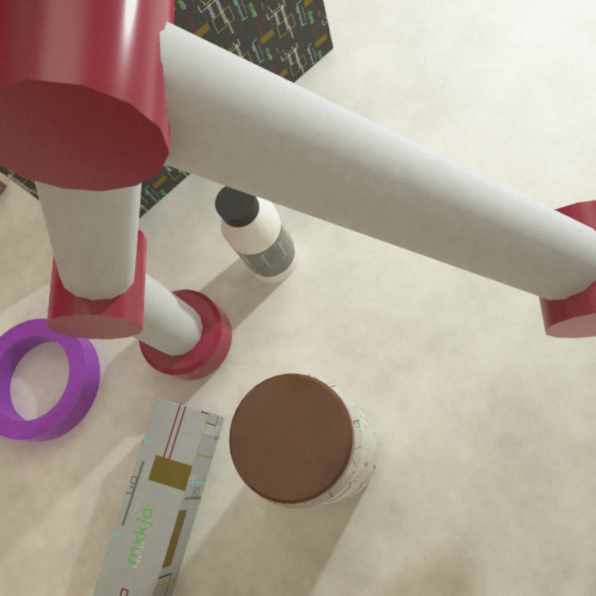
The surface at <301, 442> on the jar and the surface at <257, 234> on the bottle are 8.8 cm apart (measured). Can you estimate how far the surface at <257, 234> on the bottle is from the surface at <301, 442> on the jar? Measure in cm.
8.8 cm
